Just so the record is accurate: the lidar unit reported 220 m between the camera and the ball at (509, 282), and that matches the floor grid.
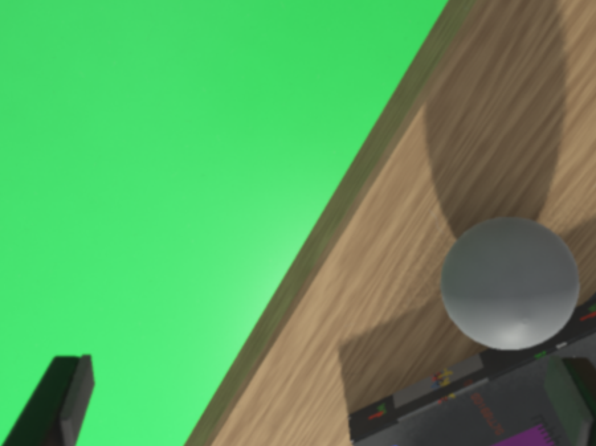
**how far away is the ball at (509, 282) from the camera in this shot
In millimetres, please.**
Roughly 220mm. The 220 m figure must have the wrong number or unit.

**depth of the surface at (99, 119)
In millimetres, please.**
Approximately 926mm.

